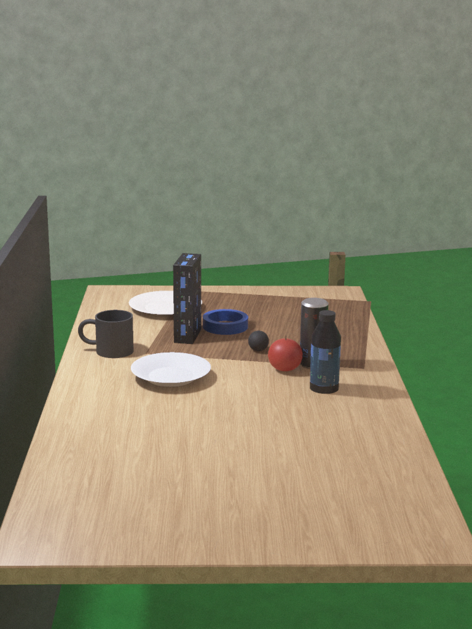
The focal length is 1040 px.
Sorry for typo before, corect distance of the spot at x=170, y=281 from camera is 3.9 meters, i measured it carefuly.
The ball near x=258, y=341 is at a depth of 1.57 meters.
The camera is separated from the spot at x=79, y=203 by 3.83 meters.
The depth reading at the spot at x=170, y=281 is 3.9 meters.
